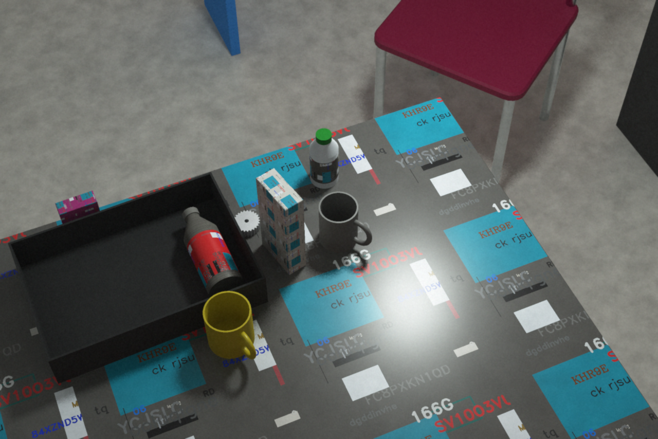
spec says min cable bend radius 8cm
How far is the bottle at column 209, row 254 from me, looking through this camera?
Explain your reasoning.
True size ≈ 6.4 cm
Opposite edges: (191, 258), (224, 242)
Size in pixels = sqrt((224 - 191)^2 + (258 - 242)^2) = 37 px
Focal length ≈ 1030 px
Depth = focal length * true size / size in pixels = 1030 * 6.4 / 37 = 178.2 cm
